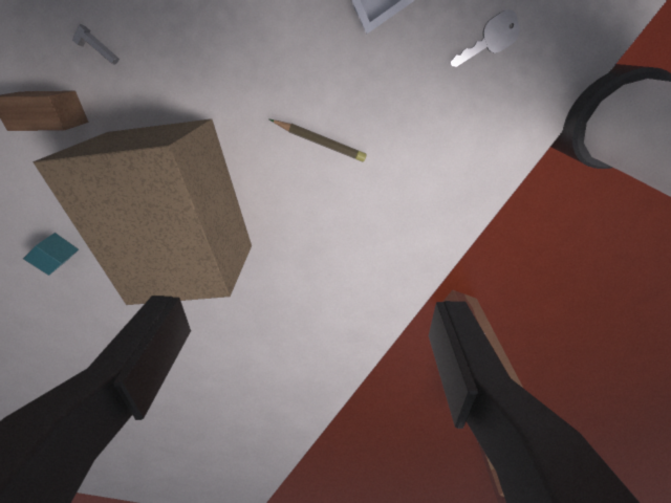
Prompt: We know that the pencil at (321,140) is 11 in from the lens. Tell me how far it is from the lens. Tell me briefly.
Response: 11 in from the camera.

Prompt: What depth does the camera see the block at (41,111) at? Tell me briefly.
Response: Depth: 9.8 in.

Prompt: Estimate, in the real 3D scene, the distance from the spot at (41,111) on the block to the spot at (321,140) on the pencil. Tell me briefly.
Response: I get 8.6 in.

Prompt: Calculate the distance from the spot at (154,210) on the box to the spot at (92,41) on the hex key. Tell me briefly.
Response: Straight line: 5.5 in.

